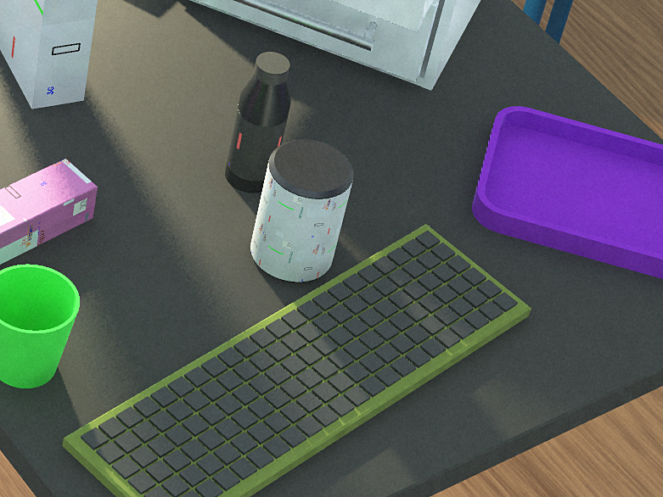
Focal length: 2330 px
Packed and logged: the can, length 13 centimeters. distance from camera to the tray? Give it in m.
2.26 m.
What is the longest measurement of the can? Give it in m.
0.13 m end to end.
